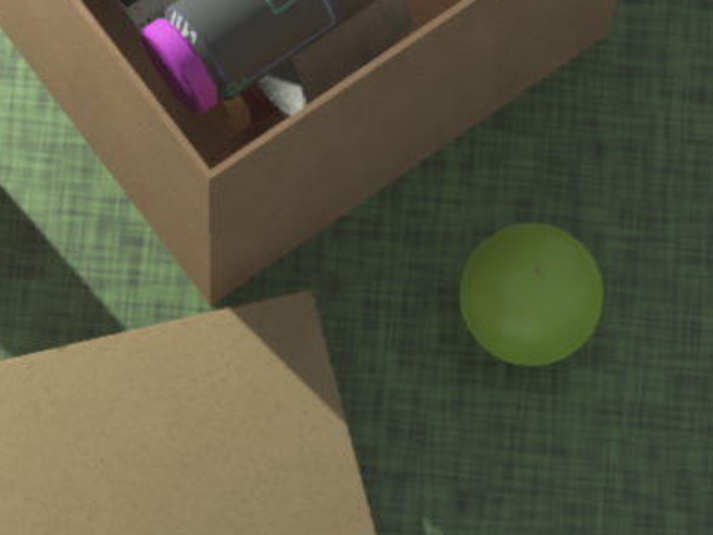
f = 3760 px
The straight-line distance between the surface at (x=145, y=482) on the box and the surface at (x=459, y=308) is 0.22 metres.
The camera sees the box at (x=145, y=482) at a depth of 2.18 metres.
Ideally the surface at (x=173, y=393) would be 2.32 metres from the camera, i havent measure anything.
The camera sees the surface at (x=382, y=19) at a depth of 2.19 metres.
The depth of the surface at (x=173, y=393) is 2.19 metres.
